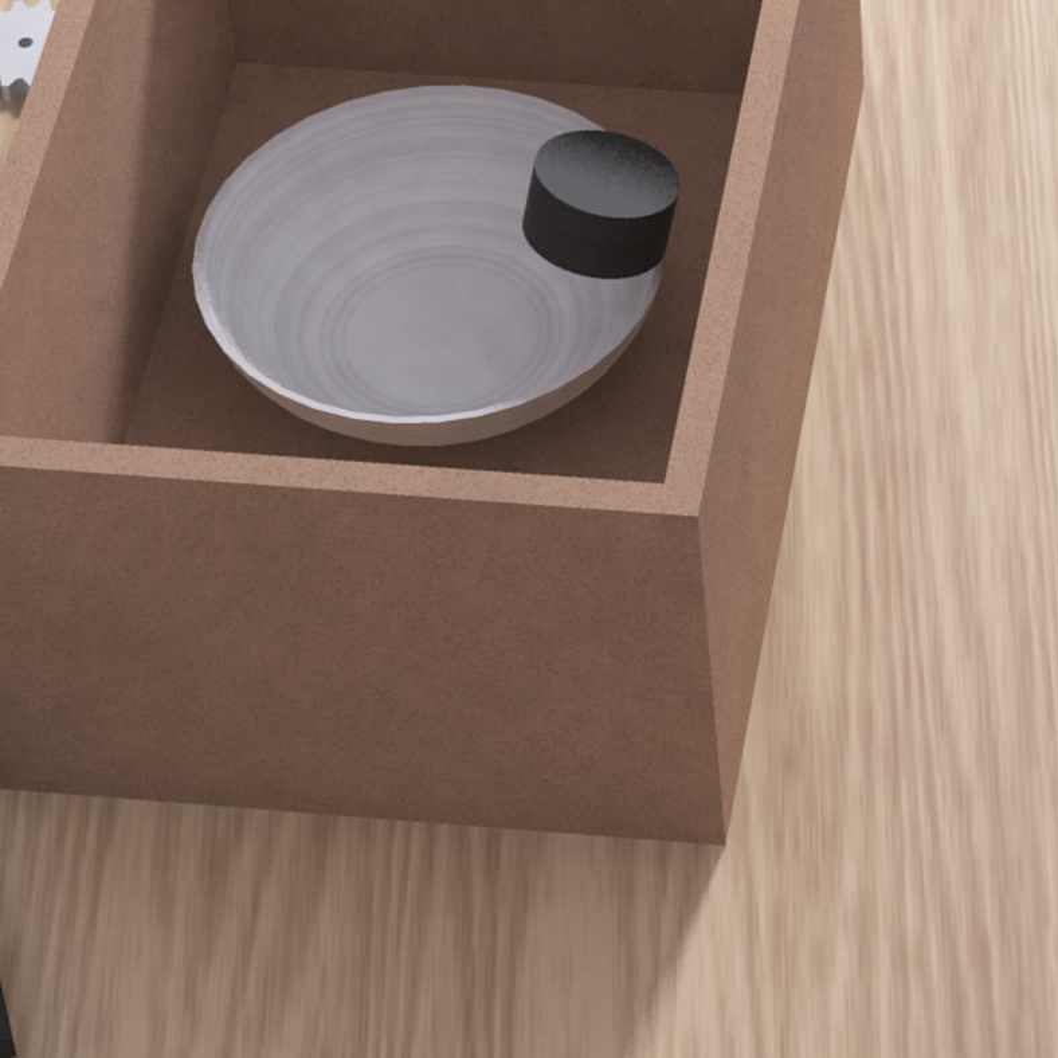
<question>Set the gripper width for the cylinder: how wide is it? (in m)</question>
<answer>0.05 m.</answer>
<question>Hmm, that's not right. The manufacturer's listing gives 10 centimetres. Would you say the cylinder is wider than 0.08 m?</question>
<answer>Yes.</answer>
